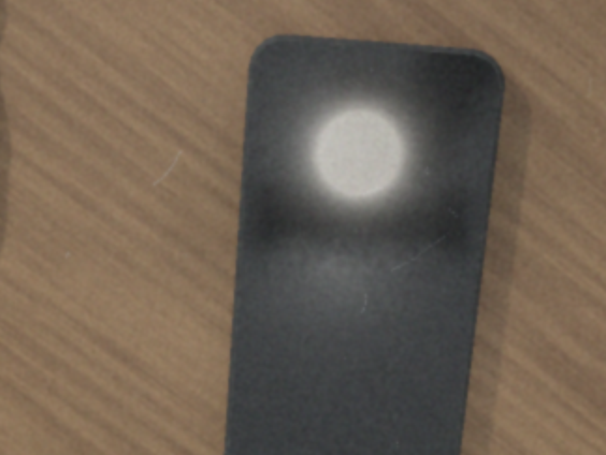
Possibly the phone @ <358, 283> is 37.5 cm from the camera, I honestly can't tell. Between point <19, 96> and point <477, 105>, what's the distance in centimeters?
14.3 cm.
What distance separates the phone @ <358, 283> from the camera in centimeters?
29.2 cm.
